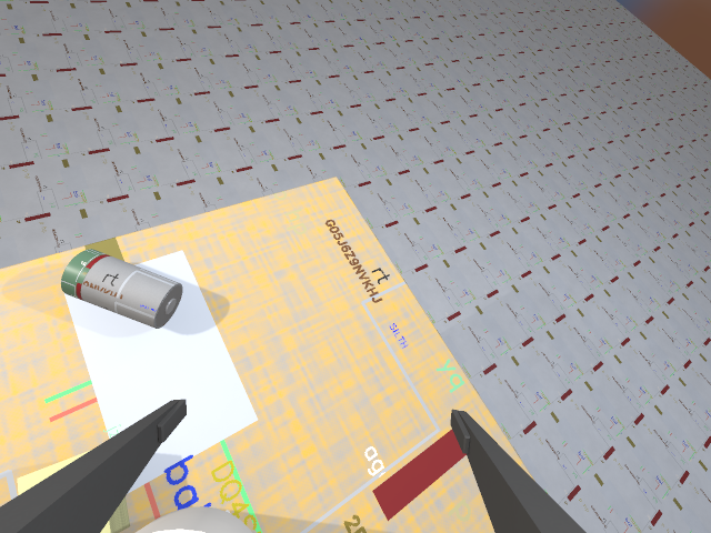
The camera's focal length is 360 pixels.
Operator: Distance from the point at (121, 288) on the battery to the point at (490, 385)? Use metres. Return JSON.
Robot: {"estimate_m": 1.168}
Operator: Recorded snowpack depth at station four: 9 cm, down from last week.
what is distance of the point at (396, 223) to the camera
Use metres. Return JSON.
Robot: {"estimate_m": 1.378}
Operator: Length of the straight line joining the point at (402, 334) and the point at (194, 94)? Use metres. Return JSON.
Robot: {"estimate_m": 1.501}
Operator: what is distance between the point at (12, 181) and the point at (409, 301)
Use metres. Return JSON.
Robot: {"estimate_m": 1.334}
